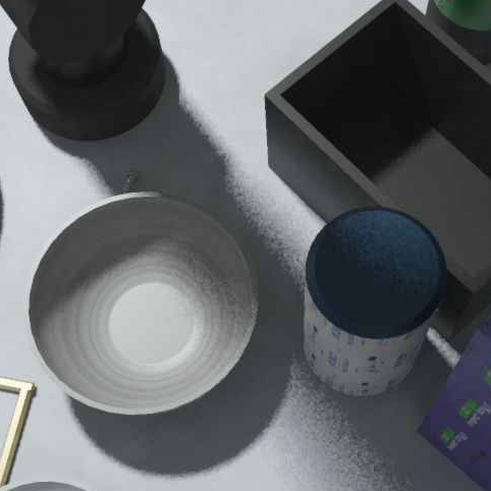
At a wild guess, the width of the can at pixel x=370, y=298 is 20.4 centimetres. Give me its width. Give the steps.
Distance from the camera ≈ 44.7 cm
Opposite edges: (305, 299), (439, 303)
Span in the image = sqrt((439 - 305)^2 + (303 - 299)^2) = 134 px
Focal length ≈ 970 px
Physical span = distance from the camera * span in the image / focal length = 44.7 * 134 / 970 = 6.2 cm
